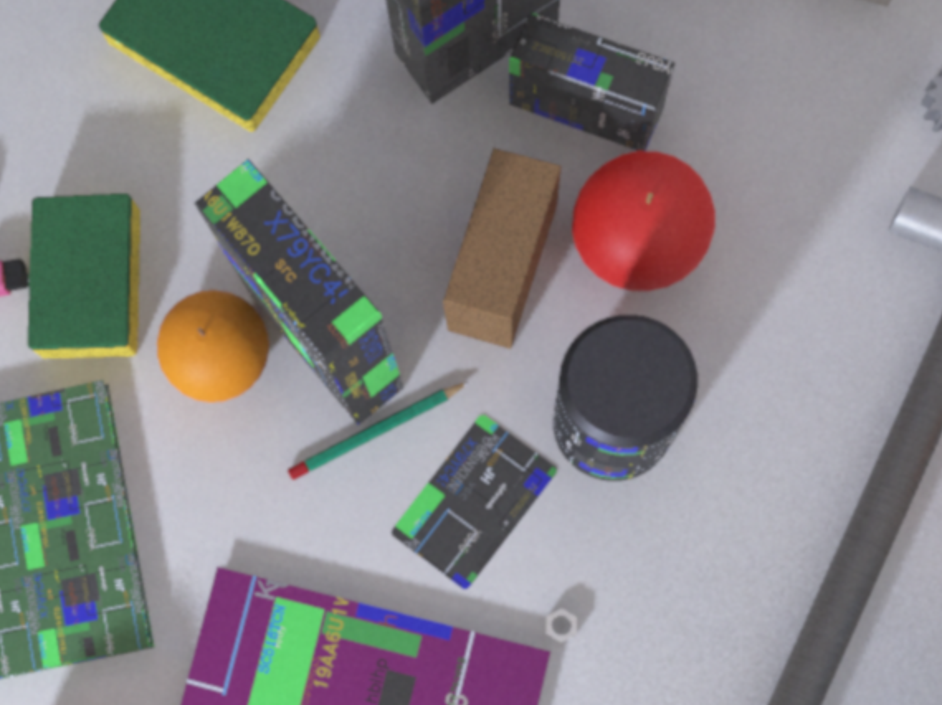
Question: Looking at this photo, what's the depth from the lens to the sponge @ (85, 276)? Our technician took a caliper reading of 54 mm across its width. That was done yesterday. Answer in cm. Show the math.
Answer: Actual size ≈ 5.4 cm (as stated)
Opposite edges: (30, 274), (137, 276)
Apparent size = sqrt((137 - 30)^2 + (276 - 274)^2) = 107 px
Focal length ≈ 1580 px
Distance = focal length * actual size / apparent size = 1580 * 5.4 / 107 = 79.7 cm
